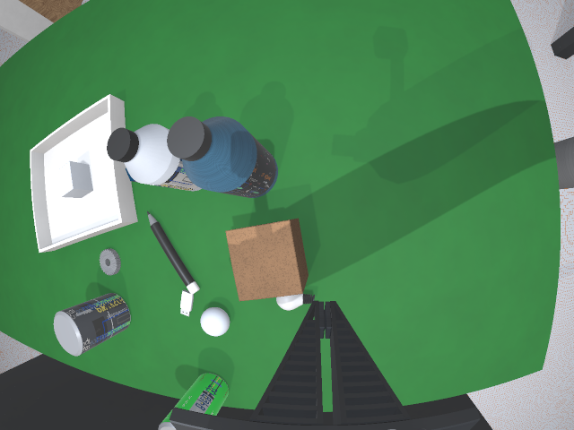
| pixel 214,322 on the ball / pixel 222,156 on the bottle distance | 22.2 centimeters |
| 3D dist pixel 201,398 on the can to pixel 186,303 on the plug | 13.5 centimeters |
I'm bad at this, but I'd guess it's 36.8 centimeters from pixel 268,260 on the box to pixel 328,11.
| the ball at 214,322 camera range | 33.2 centimeters |
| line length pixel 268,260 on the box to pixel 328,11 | 36.7 centimeters |
